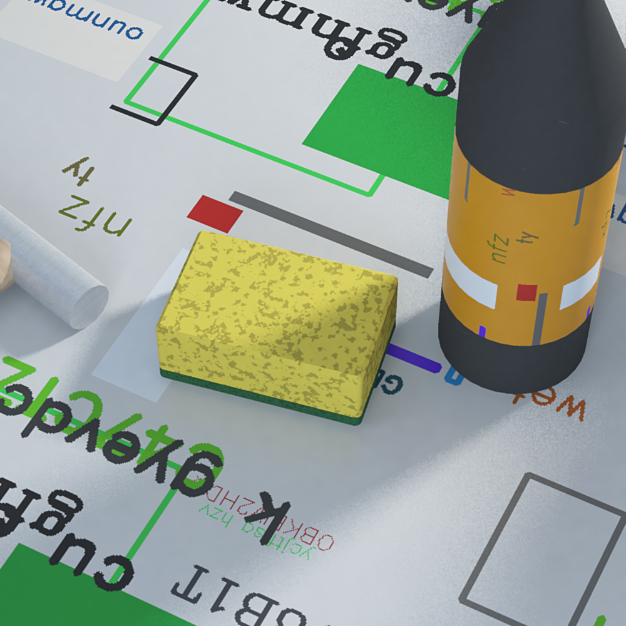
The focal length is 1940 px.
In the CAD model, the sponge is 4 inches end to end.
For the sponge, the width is 3 inches.
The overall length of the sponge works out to 4 inches.
